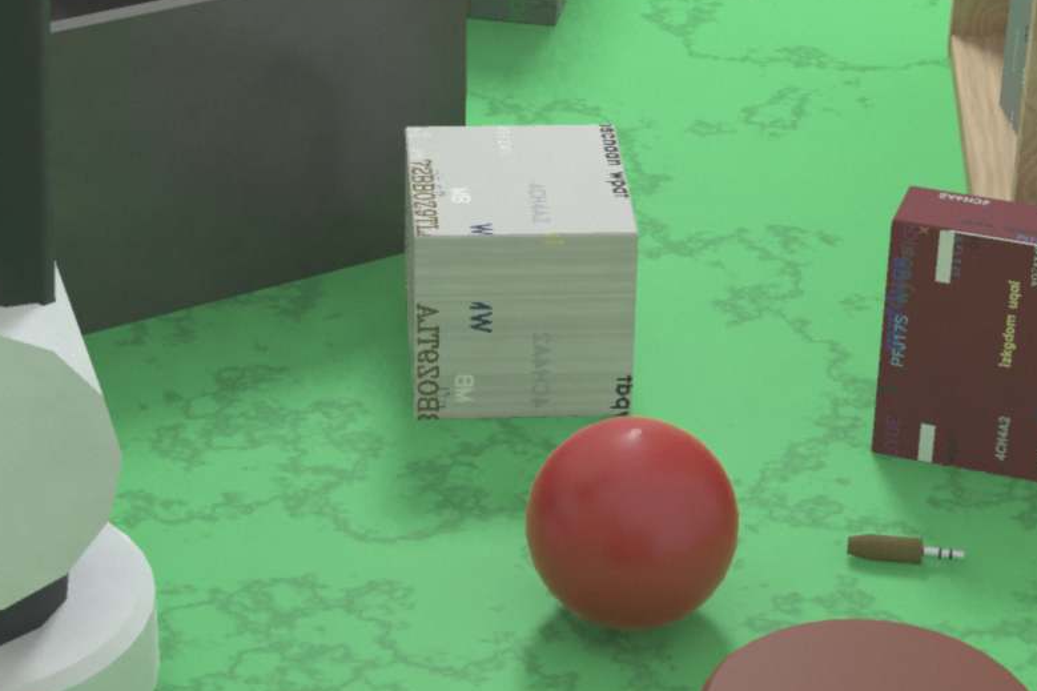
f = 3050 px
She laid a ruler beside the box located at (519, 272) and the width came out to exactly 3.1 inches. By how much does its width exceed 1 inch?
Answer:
2.1 inches
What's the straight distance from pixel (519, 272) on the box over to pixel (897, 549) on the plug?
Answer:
6.4 inches
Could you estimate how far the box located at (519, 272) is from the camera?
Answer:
41 inches
